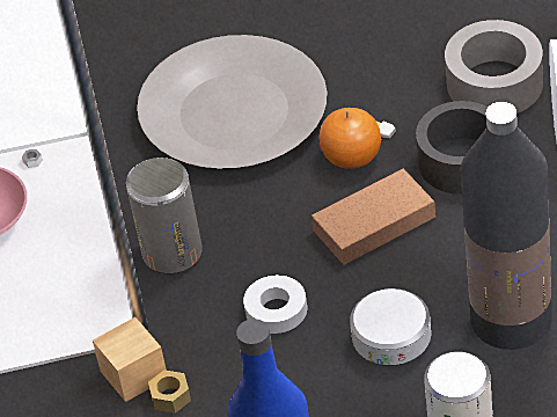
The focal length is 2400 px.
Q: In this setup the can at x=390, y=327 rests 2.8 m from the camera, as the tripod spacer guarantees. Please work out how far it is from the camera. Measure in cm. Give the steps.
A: Distance from the camera = 280.0 cm (as stated)
So the depth is 280.0 cm.
